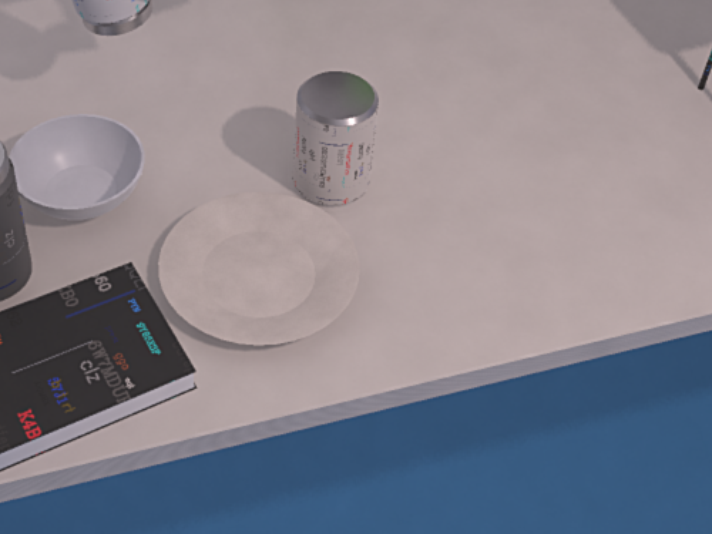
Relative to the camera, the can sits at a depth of 105 cm.
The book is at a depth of 95 cm.
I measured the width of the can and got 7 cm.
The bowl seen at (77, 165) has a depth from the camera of 113 cm.
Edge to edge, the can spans 7 cm.
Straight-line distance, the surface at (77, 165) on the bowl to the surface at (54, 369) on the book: 25 cm.
